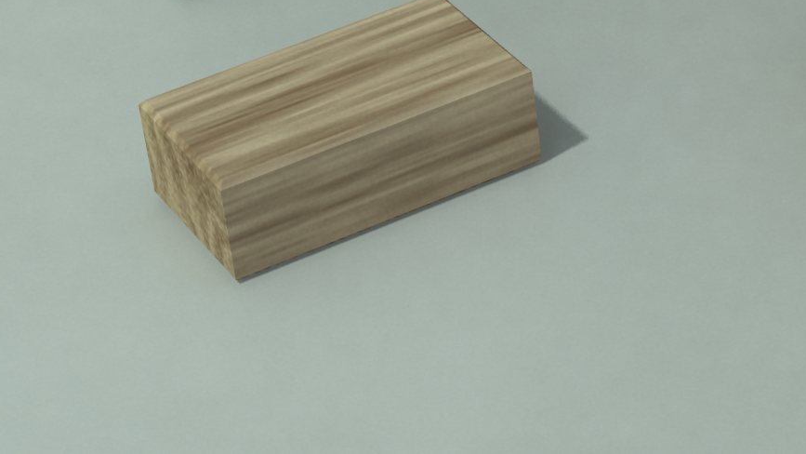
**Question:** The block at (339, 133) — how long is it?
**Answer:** roughly 71 mm

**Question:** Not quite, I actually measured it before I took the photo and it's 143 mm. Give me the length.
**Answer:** 143 mm

